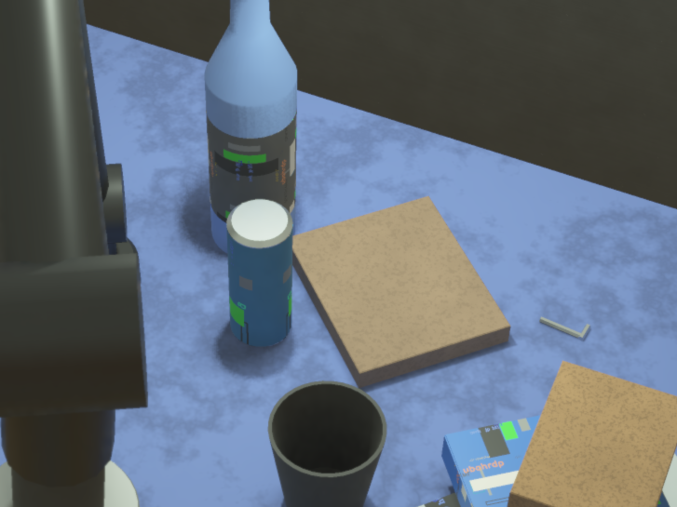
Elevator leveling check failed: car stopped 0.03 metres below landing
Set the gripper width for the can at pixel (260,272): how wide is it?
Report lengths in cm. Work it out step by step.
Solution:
Depth ≈ 132.5 cm
Edges: (228, 273), (291, 273)
Span in pixels = 291 − 228 = 63 px
Focal length ≈ 1620 px
Physical span = depth × span in pixels ÷ focal length = 132.5 × 63 ÷ 1620 = 5.2 cm
